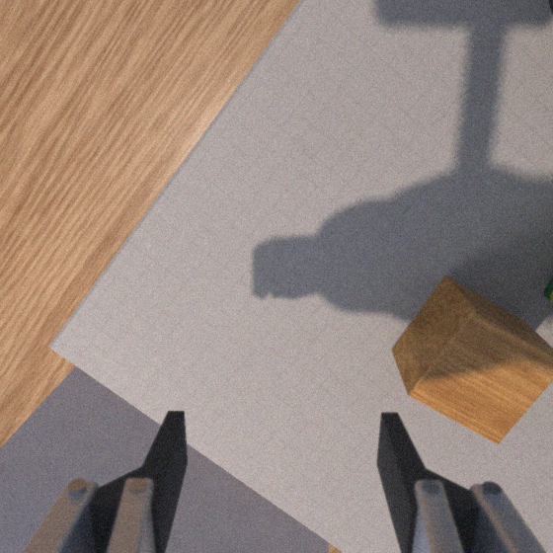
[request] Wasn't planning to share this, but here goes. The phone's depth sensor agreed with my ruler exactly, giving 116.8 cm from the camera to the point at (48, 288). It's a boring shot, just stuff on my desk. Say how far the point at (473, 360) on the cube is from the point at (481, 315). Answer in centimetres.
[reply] Approx. 2.5 cm
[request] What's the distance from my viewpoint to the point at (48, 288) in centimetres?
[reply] 116.8 cm
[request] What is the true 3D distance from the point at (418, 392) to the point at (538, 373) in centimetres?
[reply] Approx. 6.1 cm
